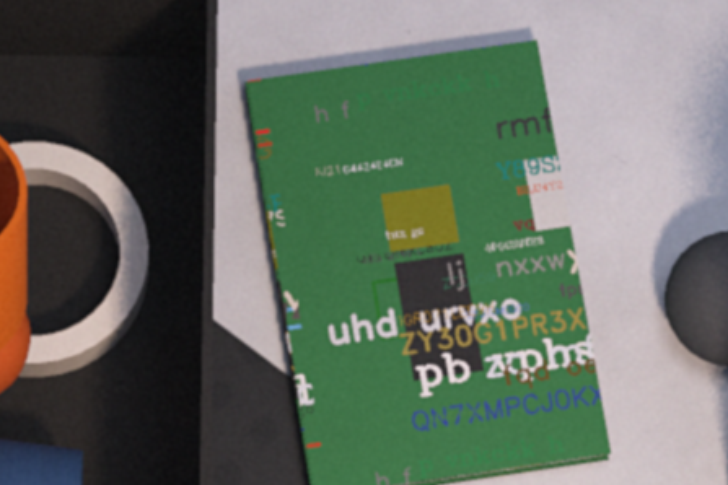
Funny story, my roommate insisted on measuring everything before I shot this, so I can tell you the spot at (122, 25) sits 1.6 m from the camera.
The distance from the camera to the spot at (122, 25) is 1.6 m.
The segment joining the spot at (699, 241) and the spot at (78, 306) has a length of 0.2 m.
